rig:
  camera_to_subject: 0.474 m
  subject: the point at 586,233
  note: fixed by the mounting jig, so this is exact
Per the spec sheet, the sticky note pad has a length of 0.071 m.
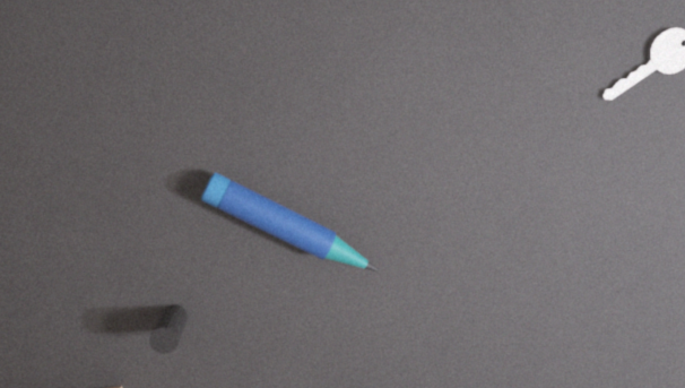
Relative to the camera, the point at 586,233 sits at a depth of 0.474 m.
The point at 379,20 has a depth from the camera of 0.421 m.
